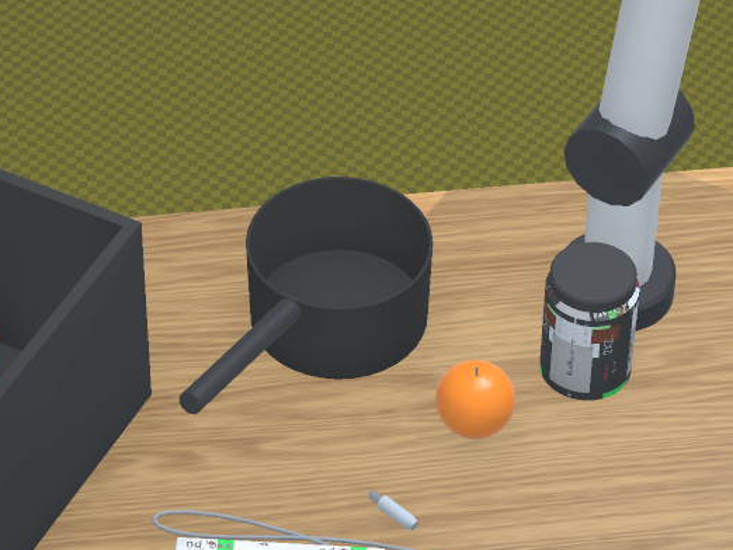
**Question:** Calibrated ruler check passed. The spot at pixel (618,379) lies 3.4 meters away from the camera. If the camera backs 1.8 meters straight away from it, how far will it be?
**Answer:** It works out to 5.2 meters.

